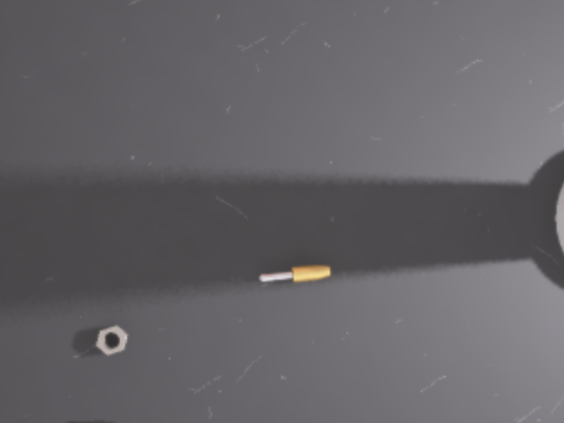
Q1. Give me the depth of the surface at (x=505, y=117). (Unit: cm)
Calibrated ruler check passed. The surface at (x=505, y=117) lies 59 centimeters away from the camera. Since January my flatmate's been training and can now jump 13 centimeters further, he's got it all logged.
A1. 59 centimeters

